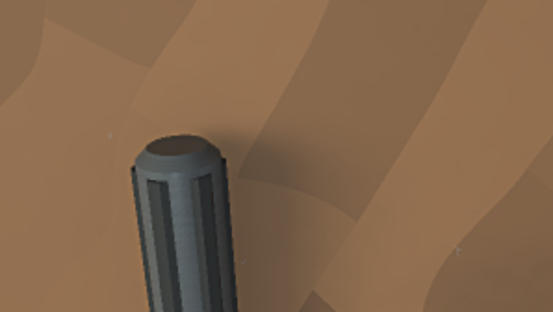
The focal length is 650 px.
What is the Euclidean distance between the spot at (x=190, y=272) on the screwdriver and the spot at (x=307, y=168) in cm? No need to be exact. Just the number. 4
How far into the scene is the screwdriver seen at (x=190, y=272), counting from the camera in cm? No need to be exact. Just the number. 16
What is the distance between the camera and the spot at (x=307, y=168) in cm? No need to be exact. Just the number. 17
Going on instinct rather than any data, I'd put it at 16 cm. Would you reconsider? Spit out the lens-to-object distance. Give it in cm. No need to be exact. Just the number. 17
